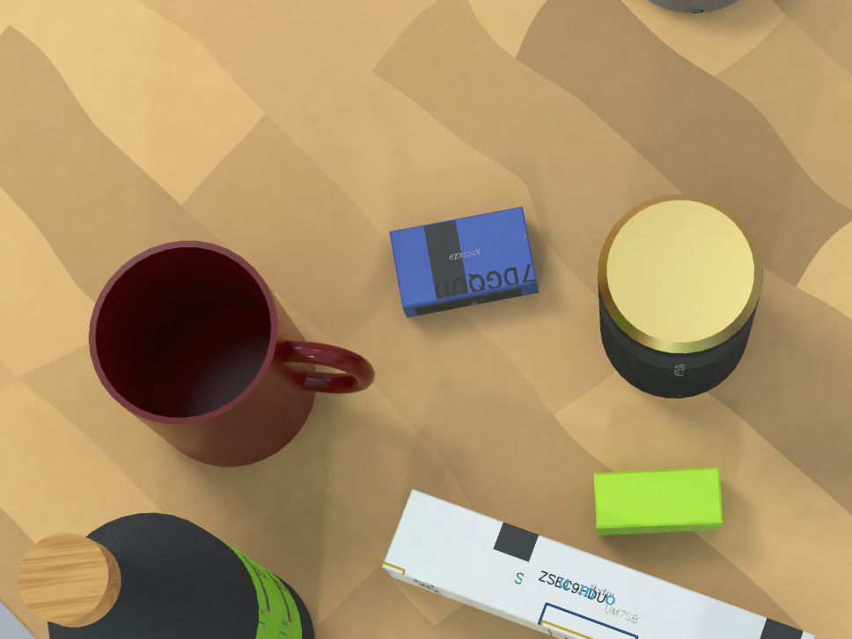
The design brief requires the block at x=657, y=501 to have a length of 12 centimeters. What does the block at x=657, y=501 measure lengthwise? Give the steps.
Distance from the camera: about 93.4 cm
Opposite edges: (595, 504), (721, 498)
Size in pixels = sqrt((721 - 595)^2 + (504 - 498)^2) = 126 px
Focal length: about 1960 px
Real size = distance from the camera * size in pixels / focal length = 93.4 * 126 / 1960 = 6.0 cm
